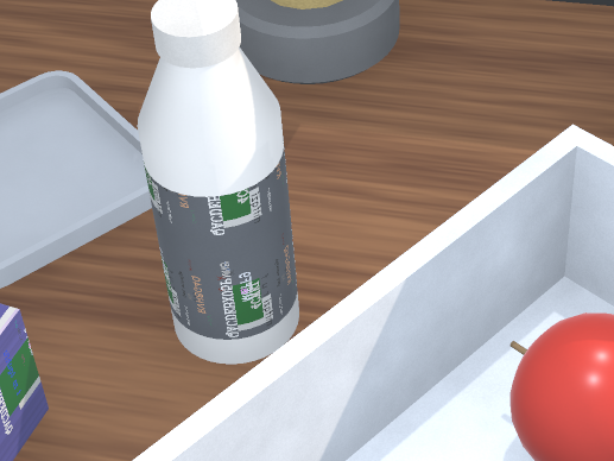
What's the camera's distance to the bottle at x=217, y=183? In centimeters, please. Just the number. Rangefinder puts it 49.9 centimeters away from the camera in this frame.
49.9
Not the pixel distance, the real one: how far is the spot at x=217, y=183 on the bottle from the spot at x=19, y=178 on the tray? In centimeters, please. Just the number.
18.5
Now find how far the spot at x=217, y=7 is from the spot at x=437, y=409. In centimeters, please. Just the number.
17.7
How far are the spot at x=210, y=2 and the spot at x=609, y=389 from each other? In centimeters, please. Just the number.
18.9
